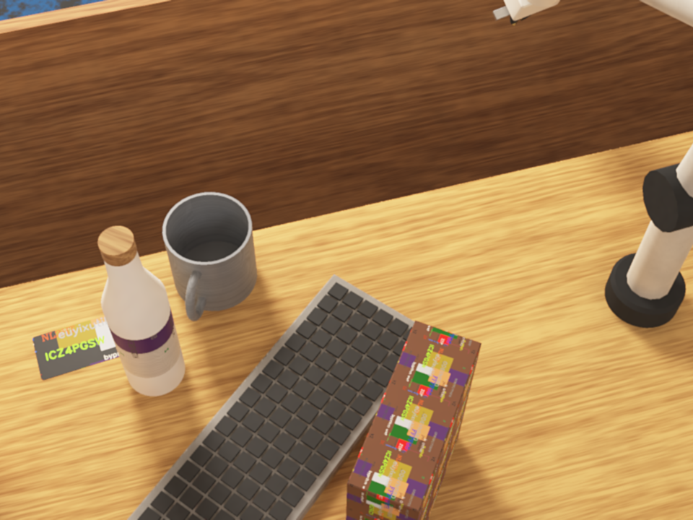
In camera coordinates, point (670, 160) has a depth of 1.19 m.
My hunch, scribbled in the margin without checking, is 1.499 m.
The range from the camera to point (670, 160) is 1.19 m.
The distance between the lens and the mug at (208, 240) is 1.11 m.
